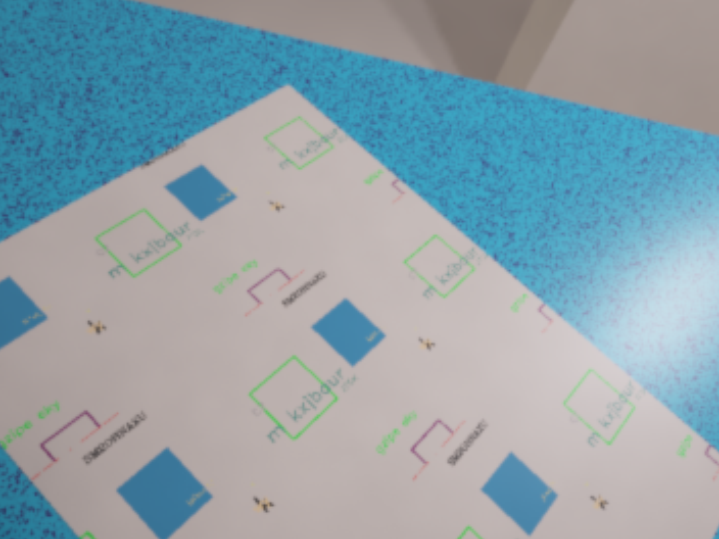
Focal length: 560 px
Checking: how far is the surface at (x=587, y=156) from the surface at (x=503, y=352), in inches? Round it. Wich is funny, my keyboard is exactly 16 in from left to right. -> 6
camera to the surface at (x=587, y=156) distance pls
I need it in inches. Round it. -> 13
